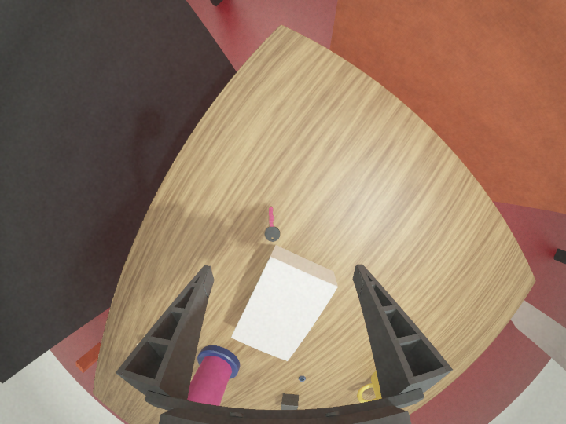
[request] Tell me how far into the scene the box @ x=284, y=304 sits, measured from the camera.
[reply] Approximately 0.298 m.
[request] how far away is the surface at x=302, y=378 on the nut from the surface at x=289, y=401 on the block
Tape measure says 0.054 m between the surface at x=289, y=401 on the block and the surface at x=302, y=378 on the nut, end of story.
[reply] Using the given value, 0.054 m.
